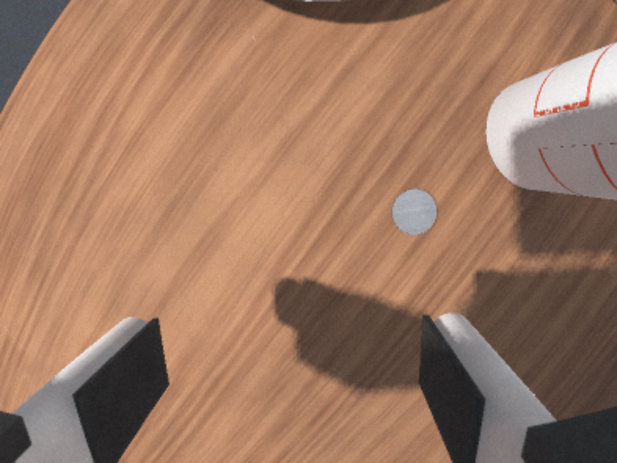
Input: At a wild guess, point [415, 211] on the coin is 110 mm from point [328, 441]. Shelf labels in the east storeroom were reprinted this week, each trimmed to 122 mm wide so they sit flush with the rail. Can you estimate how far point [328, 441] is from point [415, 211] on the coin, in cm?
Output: 13
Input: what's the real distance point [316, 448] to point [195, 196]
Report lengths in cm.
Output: 14.5
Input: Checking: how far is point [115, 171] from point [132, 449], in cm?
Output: 15.9
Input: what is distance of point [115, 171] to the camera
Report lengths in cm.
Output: 18.8
